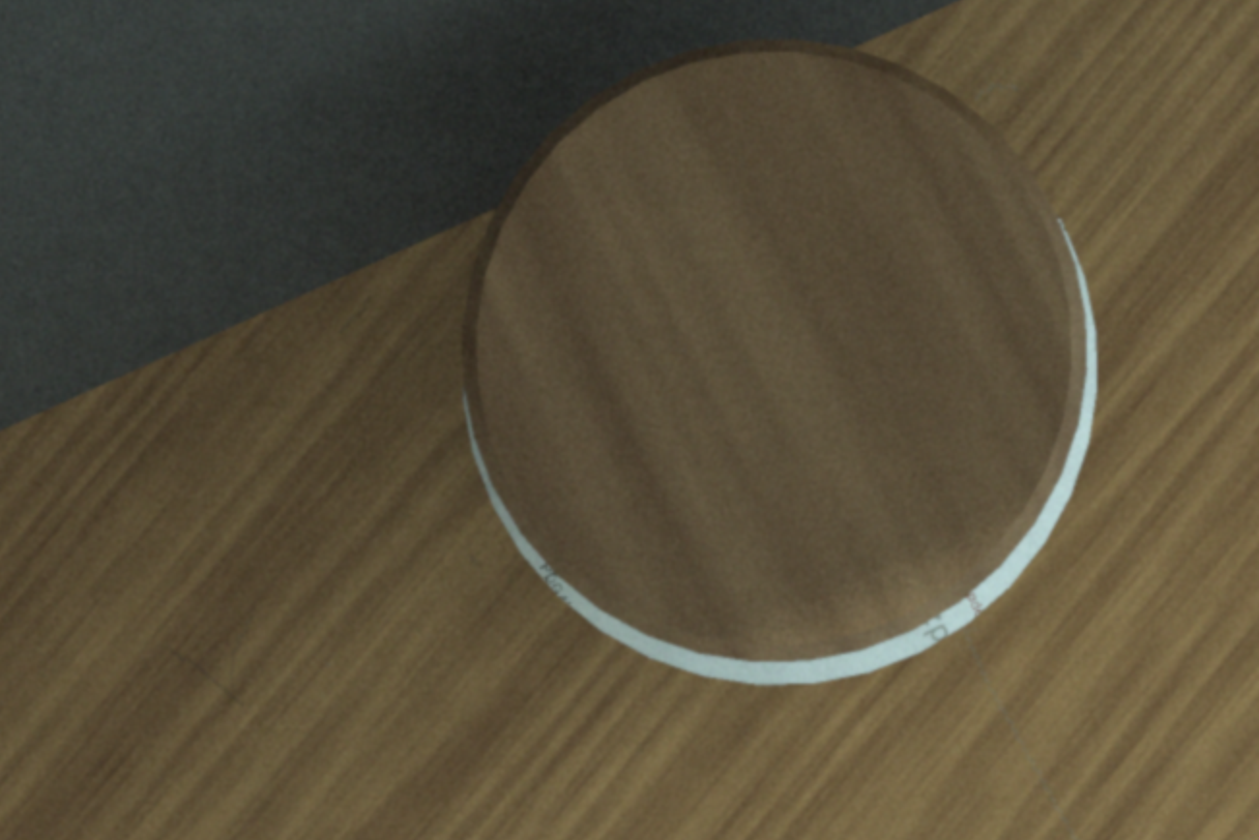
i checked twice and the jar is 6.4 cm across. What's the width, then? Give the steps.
Real size = 6.4 cm (from the question)
There's nothing to calculate: the width is 6.4 cm.
